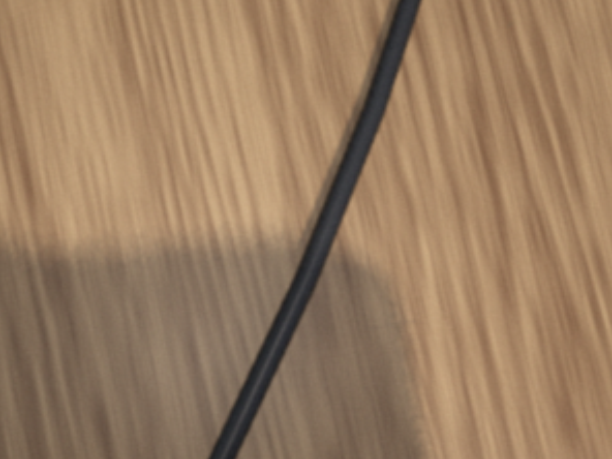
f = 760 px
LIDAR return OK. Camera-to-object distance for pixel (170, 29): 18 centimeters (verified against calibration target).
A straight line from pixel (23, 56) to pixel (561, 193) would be 12.8 centimeters long.
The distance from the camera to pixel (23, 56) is 17.4 centimeters.
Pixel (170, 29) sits 18 centimeters from the camera.
